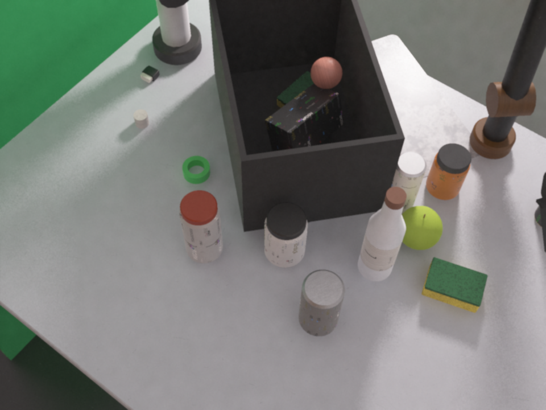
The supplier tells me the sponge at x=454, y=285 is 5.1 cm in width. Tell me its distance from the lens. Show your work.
Physical span ~ 5.1 cm (as stated)
Edge pixels: (449, 303), (461, 265)
Apparent span = sqrt((461 - 449)**2 + (303 - 265)**2) = 40 px
Focal length ~ 710 px
Distance from the camera = focal length * physical span / apparent span = 710 * 5.1 / 40 = 90.5 cm
